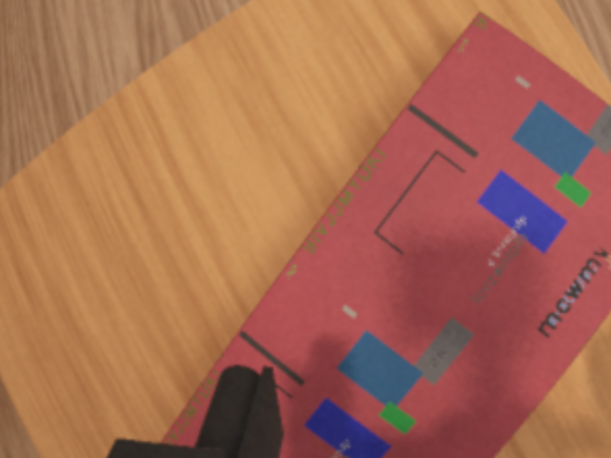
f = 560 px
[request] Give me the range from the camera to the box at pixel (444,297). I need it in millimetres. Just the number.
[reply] 202
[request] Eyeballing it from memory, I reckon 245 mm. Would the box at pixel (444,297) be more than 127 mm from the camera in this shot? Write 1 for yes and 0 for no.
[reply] 1
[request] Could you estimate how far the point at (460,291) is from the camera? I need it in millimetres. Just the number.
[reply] 201
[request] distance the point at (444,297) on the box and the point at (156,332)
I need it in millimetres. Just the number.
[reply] 134
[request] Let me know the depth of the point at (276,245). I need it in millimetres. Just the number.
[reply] 241
